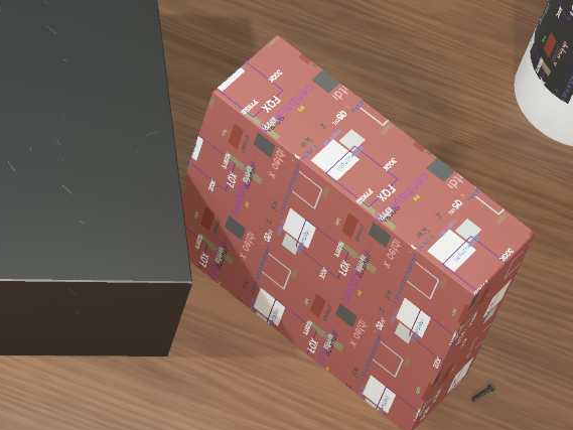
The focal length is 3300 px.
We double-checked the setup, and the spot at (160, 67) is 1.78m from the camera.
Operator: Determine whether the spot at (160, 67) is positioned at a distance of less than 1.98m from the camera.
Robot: yes
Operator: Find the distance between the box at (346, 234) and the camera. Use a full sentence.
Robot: In camera coordinates, the box at (346, 234) has a depth of 1.69m.
